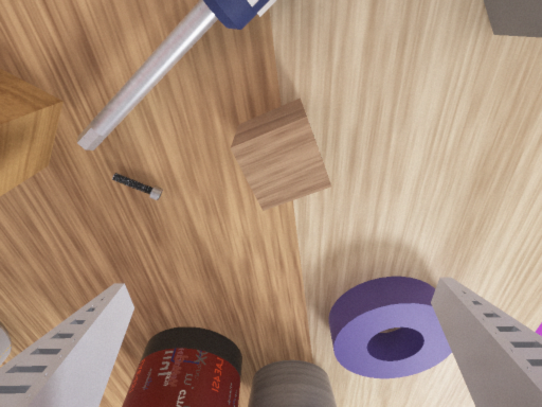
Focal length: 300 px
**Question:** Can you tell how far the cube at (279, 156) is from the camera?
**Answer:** Approx. 10.2cm.

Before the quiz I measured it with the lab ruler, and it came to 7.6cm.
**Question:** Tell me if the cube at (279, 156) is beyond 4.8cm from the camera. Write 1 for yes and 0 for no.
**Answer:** 1

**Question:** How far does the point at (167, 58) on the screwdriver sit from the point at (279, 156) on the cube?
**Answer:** Approx. 3.6cm.

